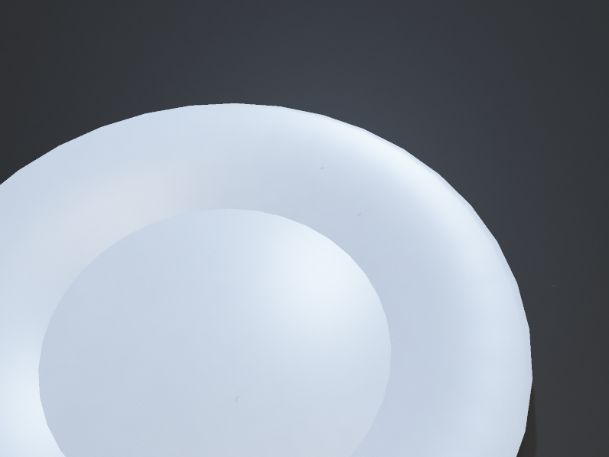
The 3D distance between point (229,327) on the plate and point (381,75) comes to 6.4 inches.
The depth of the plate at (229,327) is 12.6 inches.
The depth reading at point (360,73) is 16.3 inches.
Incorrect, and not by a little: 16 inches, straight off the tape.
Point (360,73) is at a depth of 16 inches.
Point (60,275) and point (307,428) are 4.6 inches apart.
